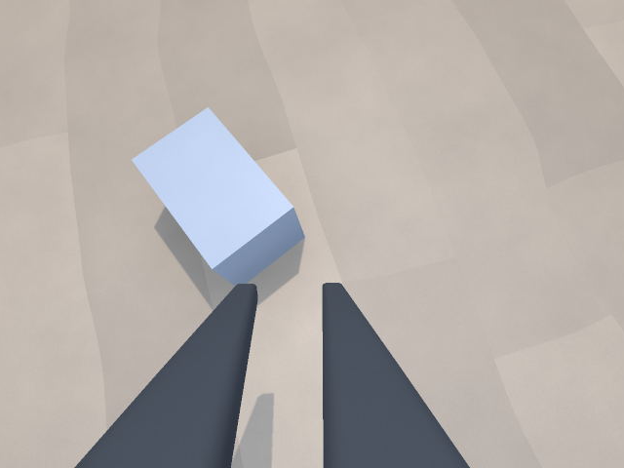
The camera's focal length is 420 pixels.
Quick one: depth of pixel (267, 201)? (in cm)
16.2 centimeters
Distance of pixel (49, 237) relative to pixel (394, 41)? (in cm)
20.4 centimeters
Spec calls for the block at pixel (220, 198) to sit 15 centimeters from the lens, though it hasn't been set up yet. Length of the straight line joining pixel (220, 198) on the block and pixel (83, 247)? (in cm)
8.7 centimeters
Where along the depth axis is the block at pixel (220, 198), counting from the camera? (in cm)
16.5 centimeters
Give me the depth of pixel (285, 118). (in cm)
21.8 centimeters
